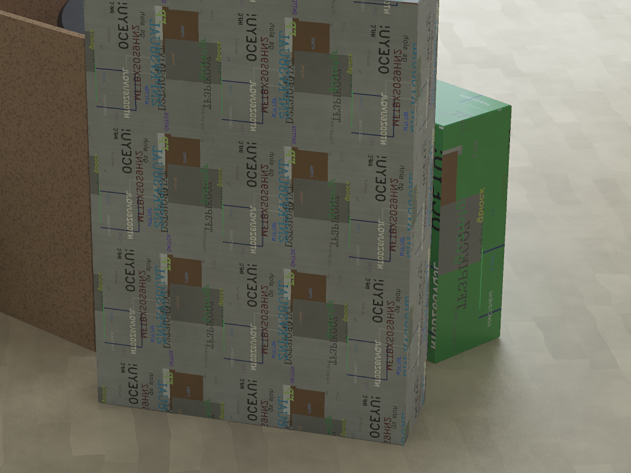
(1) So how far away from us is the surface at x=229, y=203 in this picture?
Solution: 1.217 meters.
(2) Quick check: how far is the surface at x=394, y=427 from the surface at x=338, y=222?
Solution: 0.137 meters.
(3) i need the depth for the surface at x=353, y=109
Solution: 1.173 meters.
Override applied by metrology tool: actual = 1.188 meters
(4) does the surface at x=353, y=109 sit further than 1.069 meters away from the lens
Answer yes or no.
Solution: Yes.
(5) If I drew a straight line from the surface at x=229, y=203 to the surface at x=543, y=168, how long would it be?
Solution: 0.533 meters.
